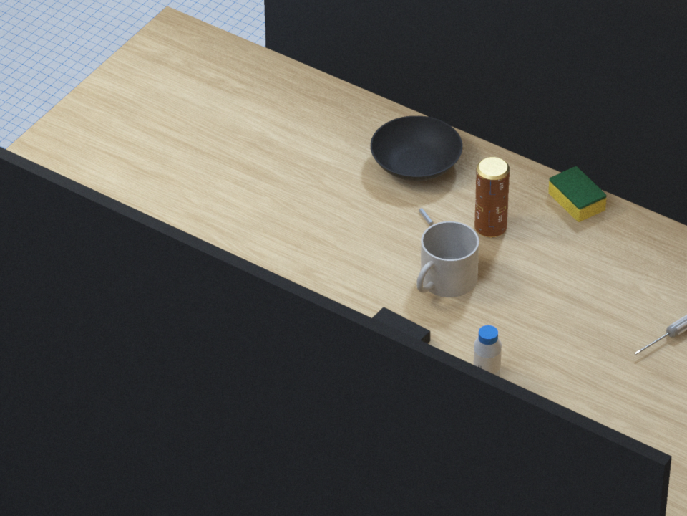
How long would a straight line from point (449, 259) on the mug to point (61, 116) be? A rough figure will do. 0.8 m
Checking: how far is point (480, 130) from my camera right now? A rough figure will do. 5.3 m
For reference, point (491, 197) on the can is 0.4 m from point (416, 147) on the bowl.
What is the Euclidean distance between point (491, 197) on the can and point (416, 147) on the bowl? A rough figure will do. 0.4 m
